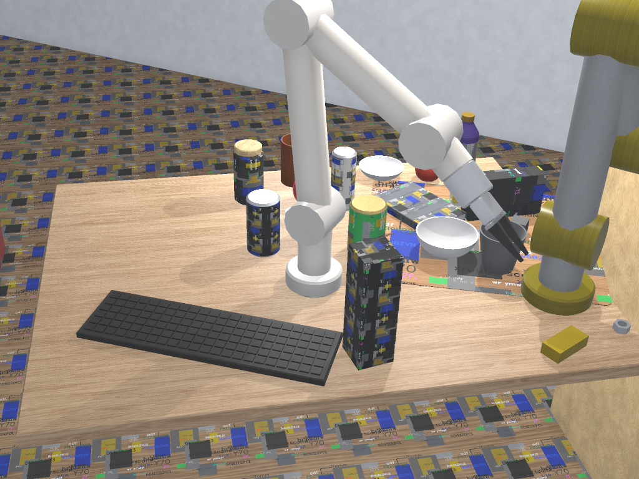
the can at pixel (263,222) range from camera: 1.6 metres.
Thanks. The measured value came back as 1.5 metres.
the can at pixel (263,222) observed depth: 1.5 metres.
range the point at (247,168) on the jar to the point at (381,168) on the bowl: 0.4 metres.
